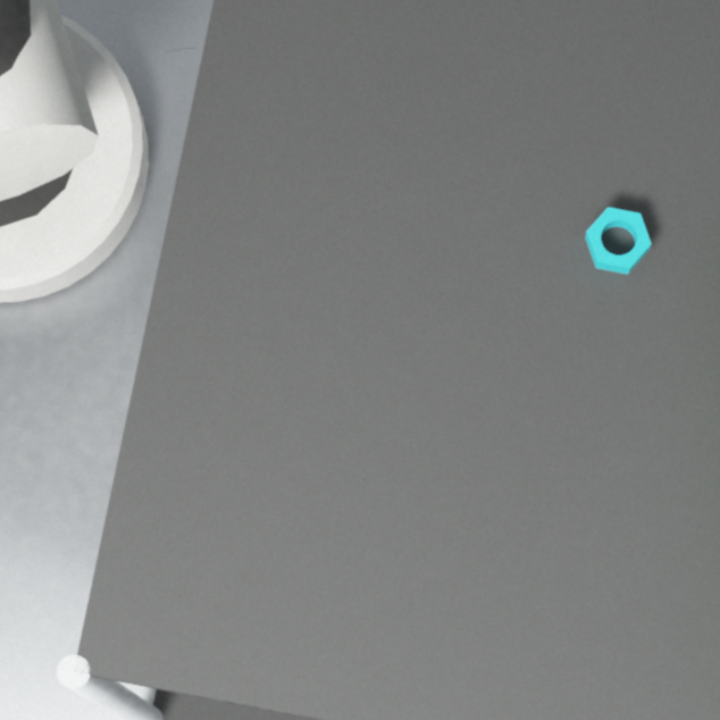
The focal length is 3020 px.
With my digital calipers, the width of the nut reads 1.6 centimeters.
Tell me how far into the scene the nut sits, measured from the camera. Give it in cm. 74.9 centimeters
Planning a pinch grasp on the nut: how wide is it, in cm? 1.6 centimeters
